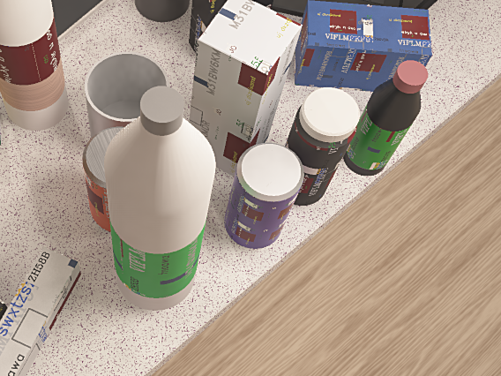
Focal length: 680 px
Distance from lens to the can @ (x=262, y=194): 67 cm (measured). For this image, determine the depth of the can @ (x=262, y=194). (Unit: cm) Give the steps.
Depth = 67.0 cm (given)
No estimate is needed, so the answer is 67.0 cm.
